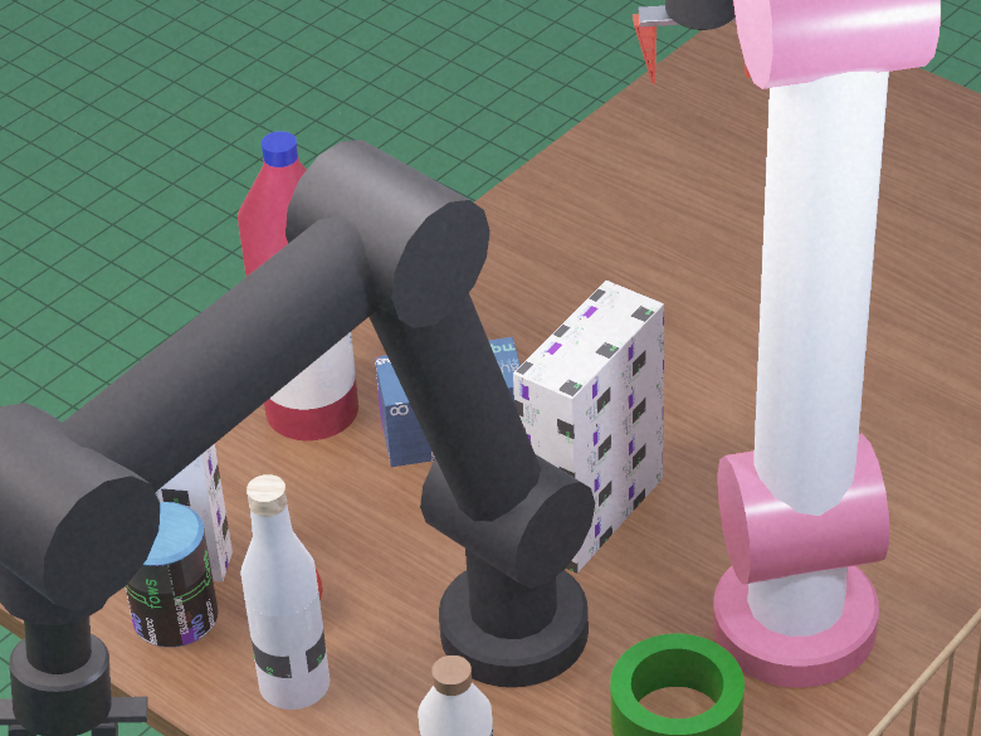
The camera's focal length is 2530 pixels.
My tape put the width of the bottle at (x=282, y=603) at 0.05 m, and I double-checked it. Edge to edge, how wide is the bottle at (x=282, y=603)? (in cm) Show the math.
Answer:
Actual span = 5.0 cm (from the question)
No estimate is needed, so the answer is 5.0 cm.
